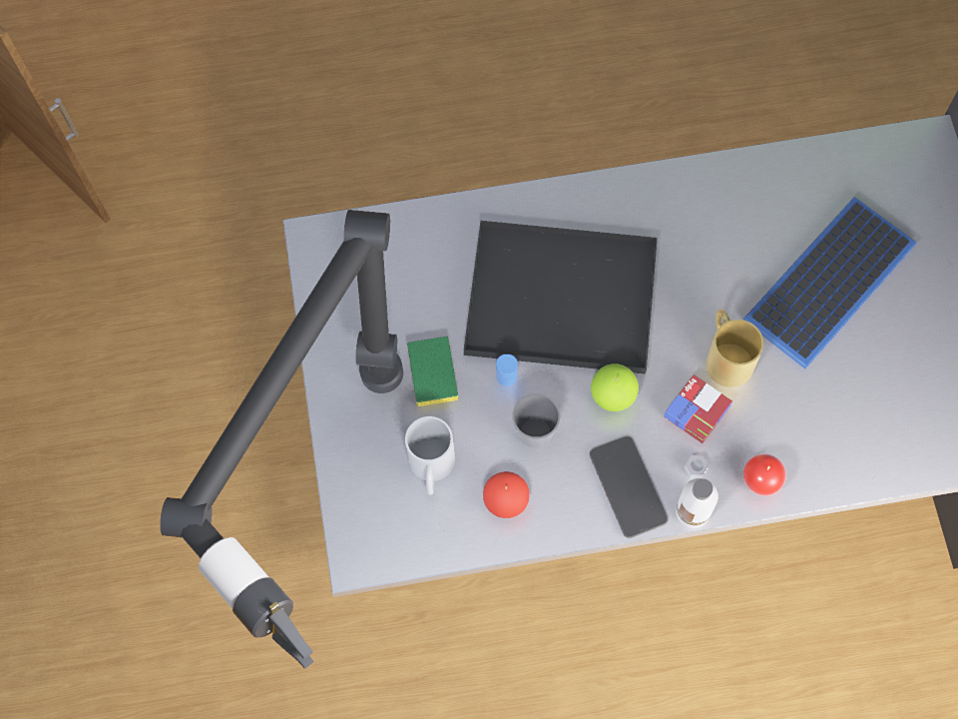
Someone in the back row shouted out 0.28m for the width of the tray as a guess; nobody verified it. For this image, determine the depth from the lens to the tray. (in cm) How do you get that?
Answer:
Physical span ≈ 29.8 cm
Opposite edges: (472, 287), (650, 305)
Apparent span = √((650 − 472)² + (305 − 287)²) = 179 px
Focal length ≈ 1470 px
Distance from the camera = focal length × physical span ÷ apparent span = 1470 × 29.8 ÷ 179 = 244.7 cm
